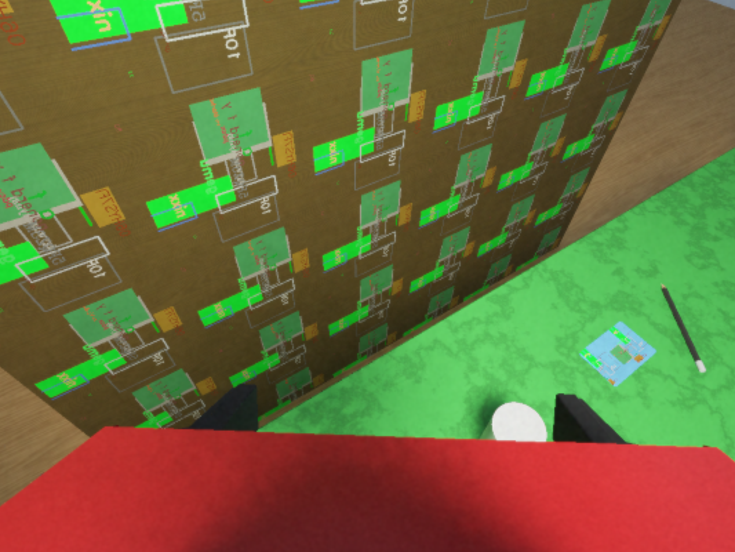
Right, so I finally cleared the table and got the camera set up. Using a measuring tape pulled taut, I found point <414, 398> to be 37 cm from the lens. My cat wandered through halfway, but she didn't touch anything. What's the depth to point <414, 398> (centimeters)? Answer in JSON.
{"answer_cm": 37}

